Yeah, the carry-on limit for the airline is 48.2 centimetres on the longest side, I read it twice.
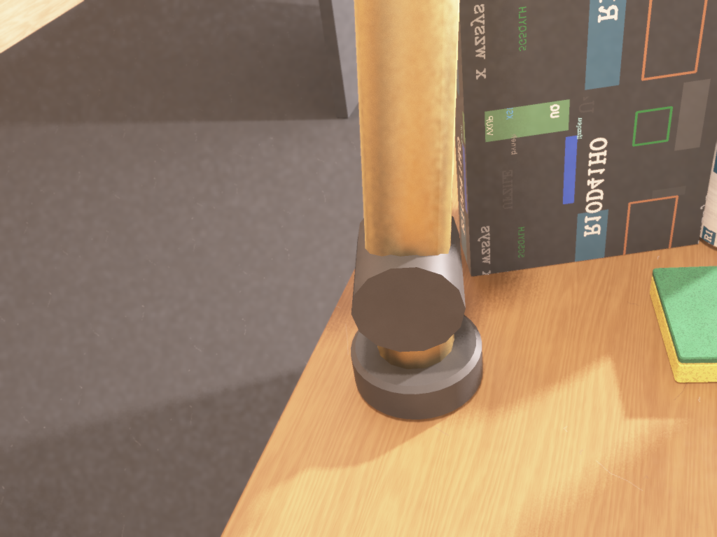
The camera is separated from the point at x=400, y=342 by 55.6 centimetres.
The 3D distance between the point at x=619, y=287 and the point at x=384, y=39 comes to 35 centimetres.
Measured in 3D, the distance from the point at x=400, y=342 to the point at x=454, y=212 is 27.2 centimetres.
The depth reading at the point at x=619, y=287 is 68.3 centimetres.
